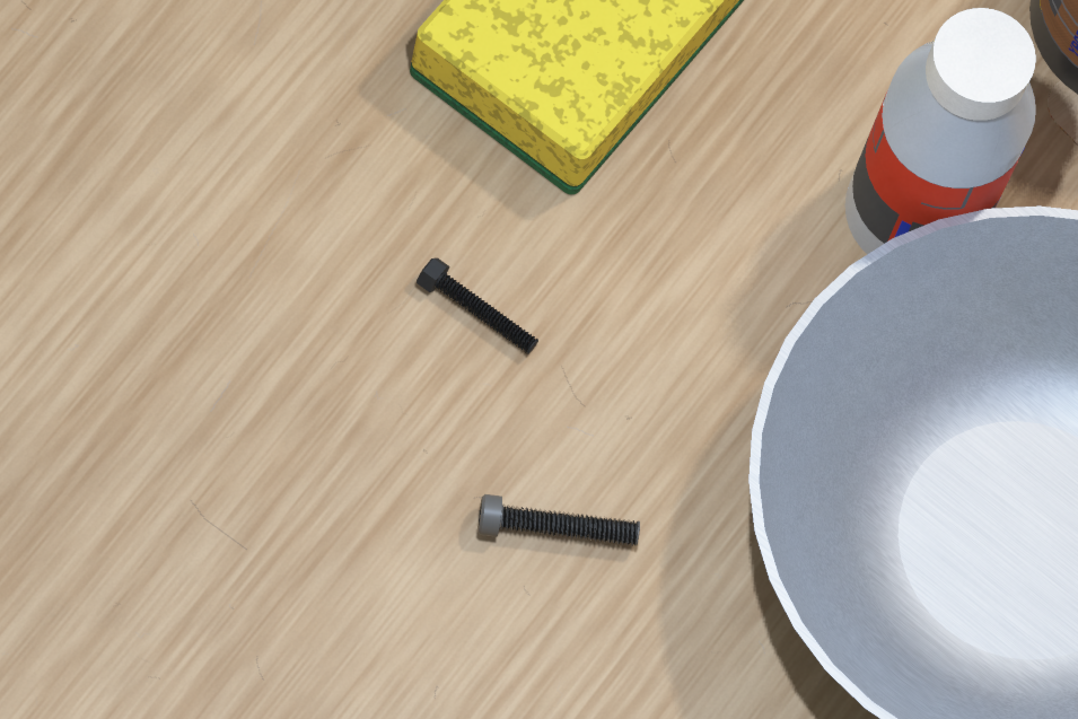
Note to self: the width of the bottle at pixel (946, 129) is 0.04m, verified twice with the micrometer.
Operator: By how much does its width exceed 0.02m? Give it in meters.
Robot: 0.02m
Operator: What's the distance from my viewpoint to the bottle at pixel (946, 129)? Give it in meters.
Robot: About 1.44m
